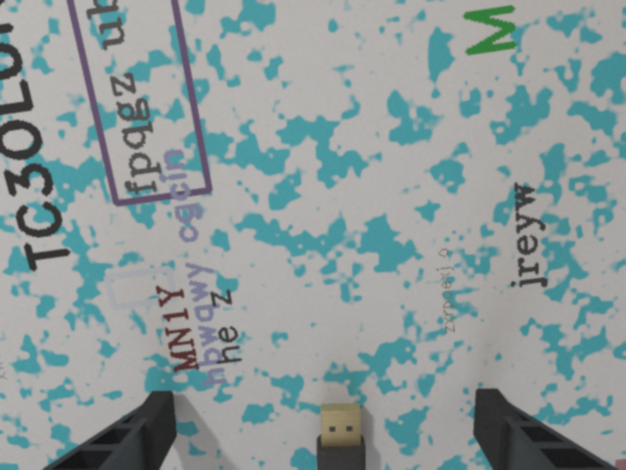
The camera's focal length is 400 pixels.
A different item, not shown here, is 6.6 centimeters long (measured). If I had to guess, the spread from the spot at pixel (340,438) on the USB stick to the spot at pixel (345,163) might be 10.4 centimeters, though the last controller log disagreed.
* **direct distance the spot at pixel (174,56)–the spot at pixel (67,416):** 11.7 centimeters.
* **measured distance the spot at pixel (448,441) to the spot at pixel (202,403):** 8.1 centimeters.
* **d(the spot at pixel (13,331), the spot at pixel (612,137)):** 18.7 centimeters.
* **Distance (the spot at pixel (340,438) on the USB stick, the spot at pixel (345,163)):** 8.3 centimeters.
